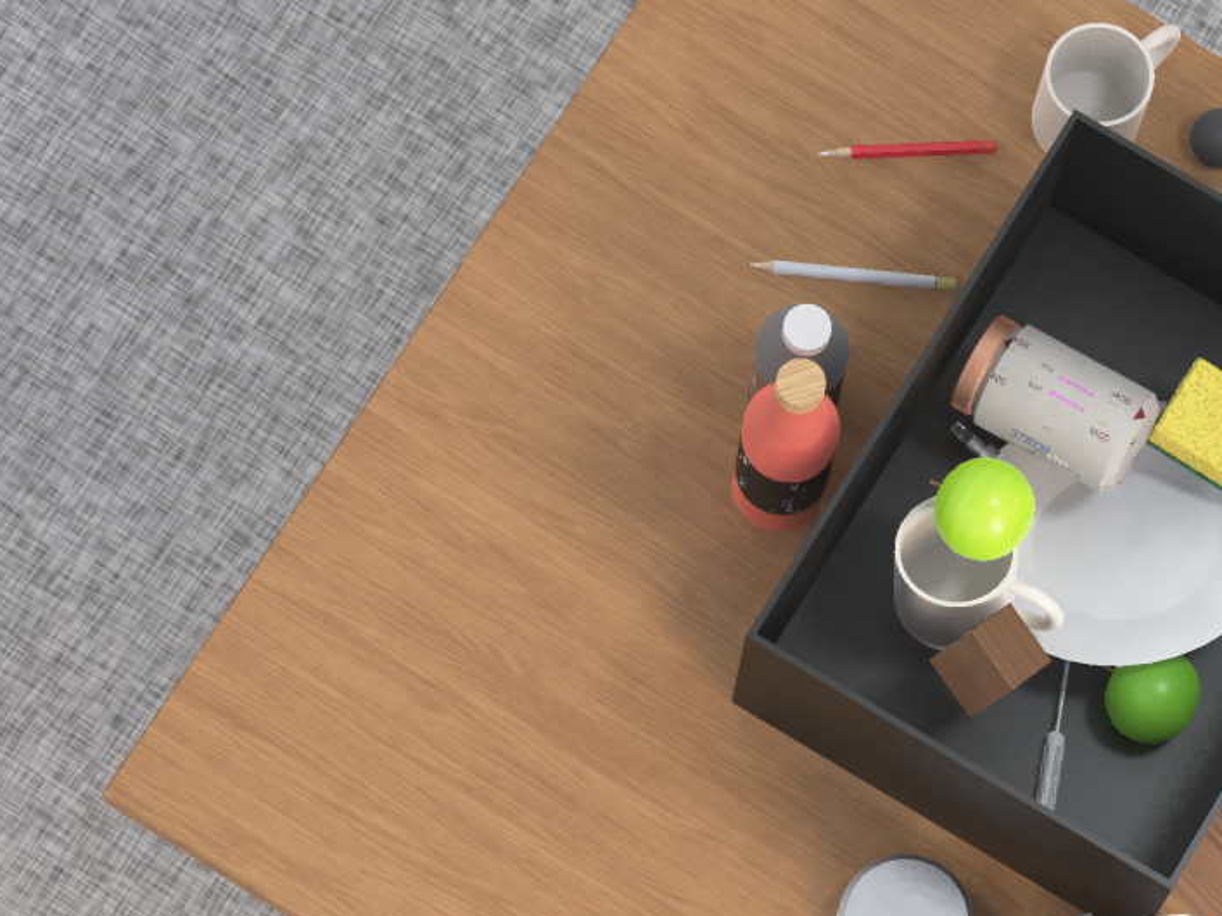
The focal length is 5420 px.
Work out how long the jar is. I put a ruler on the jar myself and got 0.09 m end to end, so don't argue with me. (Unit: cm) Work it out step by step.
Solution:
Real size ~ 9.0 cm, as given
No estimate is needed, so the answer is 9.0 cm.
